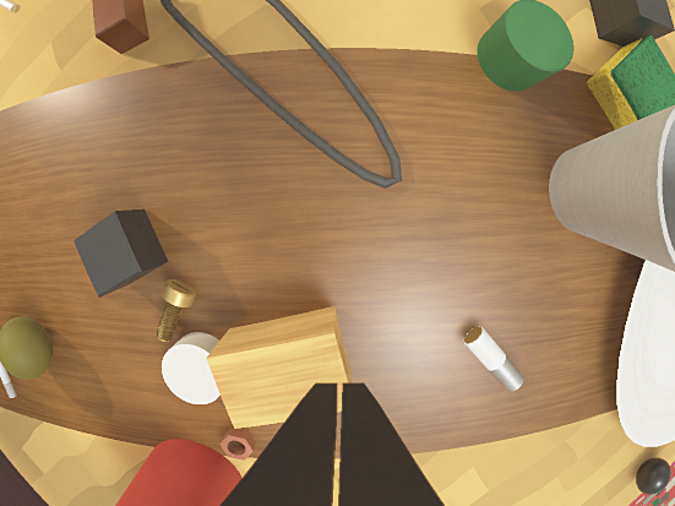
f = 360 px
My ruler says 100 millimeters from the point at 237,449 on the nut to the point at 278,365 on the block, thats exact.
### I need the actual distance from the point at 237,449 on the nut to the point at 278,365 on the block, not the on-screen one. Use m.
0.1 m

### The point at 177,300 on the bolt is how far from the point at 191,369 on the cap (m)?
Roughly 0.04 m

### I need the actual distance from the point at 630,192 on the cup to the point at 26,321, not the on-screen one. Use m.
Roughly 0.345 m

